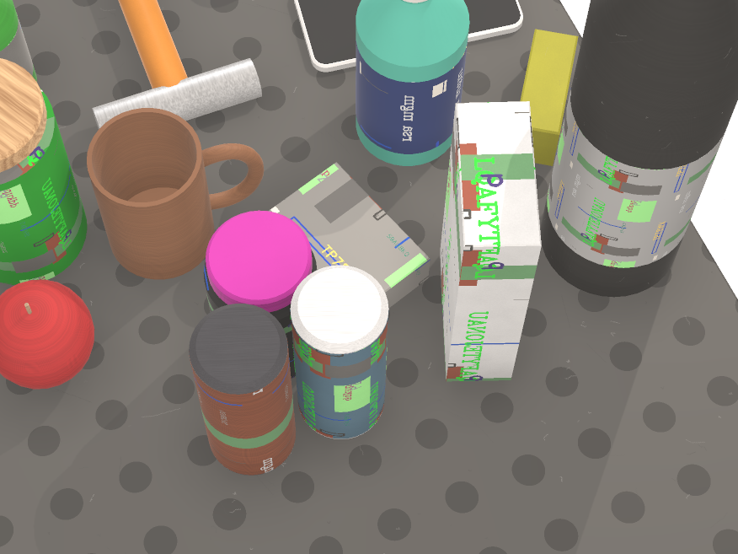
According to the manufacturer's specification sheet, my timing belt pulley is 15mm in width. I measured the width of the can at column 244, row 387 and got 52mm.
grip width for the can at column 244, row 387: 52mm.
